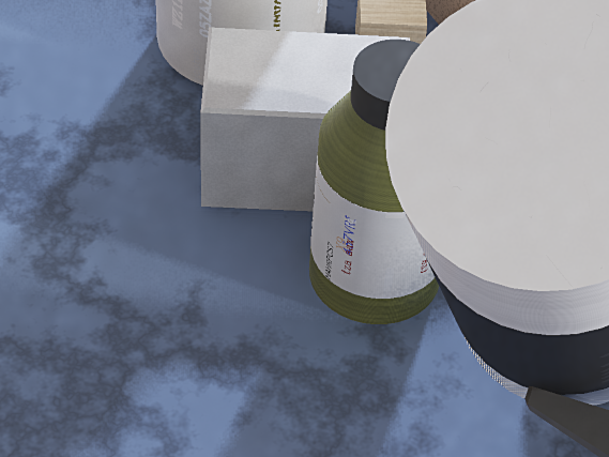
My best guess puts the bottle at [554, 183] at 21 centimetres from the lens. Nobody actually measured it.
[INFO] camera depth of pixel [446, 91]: 28.9 centimetres
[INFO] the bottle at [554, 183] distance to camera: 28 centimetres
